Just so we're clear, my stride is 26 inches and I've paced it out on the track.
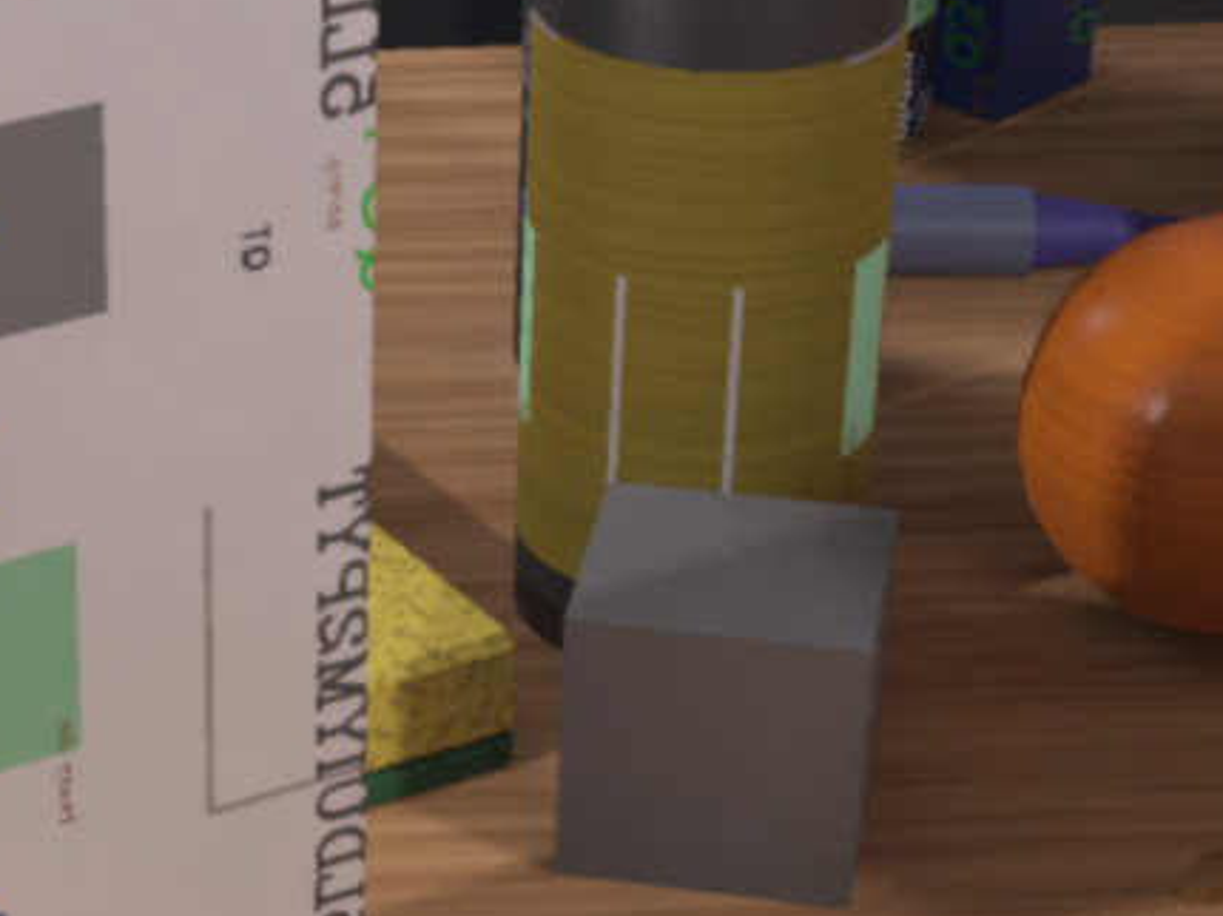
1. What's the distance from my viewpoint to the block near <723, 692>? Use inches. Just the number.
23.8
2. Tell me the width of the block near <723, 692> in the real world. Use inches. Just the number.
1.9
